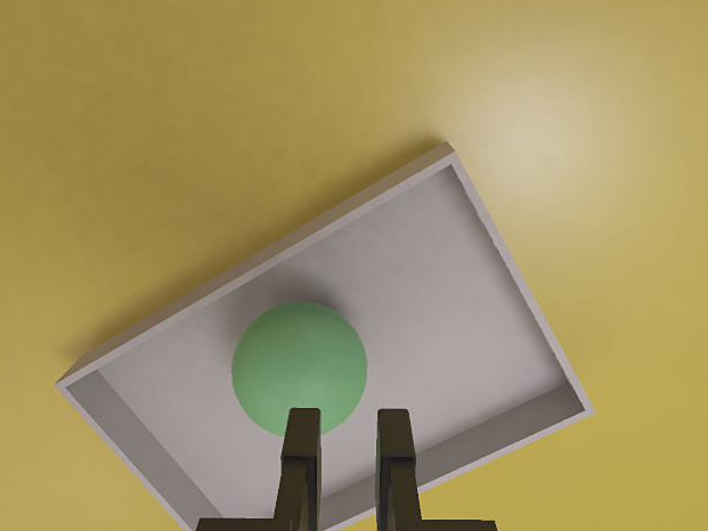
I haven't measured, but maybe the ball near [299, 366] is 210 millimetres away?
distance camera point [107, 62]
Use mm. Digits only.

207

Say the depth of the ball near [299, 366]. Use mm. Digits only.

191

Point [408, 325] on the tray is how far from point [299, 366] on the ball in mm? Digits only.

61

